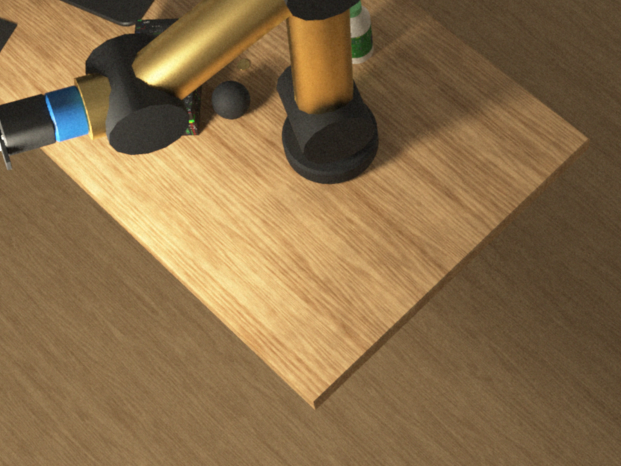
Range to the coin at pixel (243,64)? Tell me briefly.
I'd say 2.16 m.
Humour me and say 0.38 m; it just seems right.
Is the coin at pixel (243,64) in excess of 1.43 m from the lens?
Yep.
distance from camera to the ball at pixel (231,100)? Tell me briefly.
2.08 m.
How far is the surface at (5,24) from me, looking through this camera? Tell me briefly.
2.24 m.
